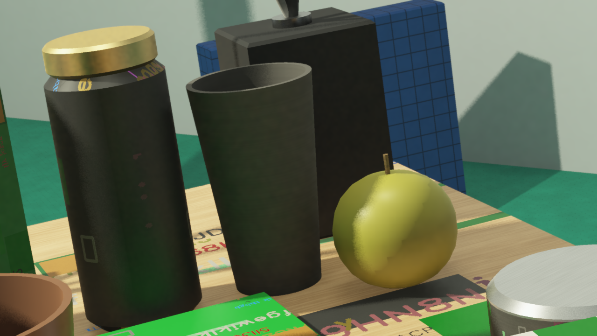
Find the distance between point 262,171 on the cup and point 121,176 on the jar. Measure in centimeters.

7.3 centimetres

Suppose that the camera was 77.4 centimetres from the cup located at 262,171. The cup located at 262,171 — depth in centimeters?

77.4 centimetres

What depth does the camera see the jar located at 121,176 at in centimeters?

74.6 centimetres

